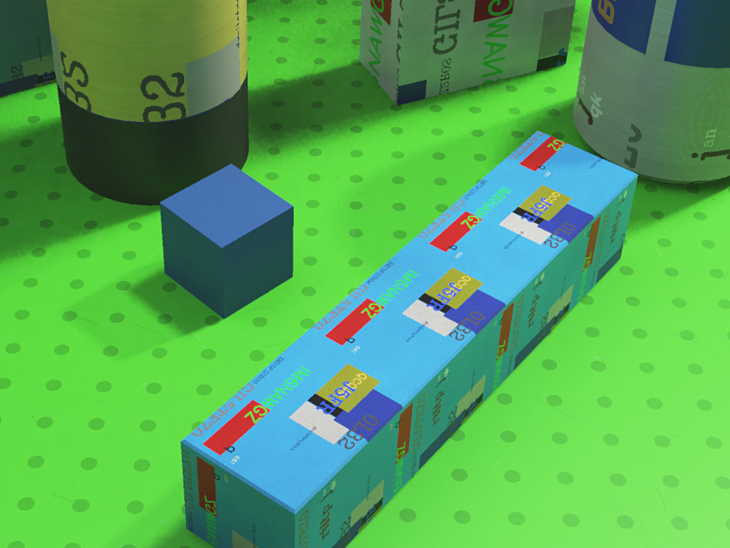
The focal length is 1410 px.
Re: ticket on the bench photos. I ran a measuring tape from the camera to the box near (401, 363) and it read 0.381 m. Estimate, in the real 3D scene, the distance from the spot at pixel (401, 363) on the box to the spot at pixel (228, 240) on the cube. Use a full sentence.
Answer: Going straight from the spot at pixel (401, 363) on the box to the spot at pixel (228, 240) on the cube covers 0.077 m.
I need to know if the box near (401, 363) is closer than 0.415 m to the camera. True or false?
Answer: true
